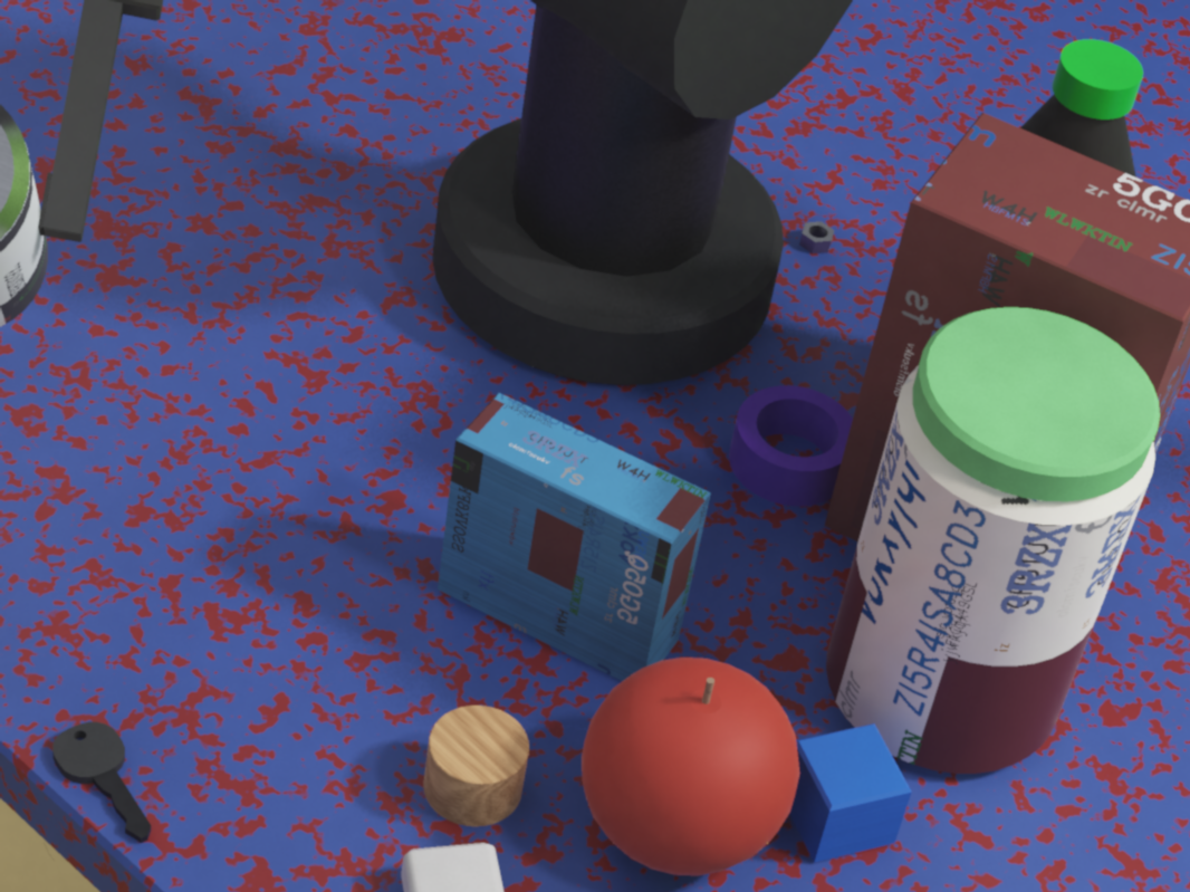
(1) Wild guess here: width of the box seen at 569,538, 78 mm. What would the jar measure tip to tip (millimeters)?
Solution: 165 mm
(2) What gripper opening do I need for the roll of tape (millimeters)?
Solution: 42 mm
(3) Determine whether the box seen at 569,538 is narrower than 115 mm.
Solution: yes
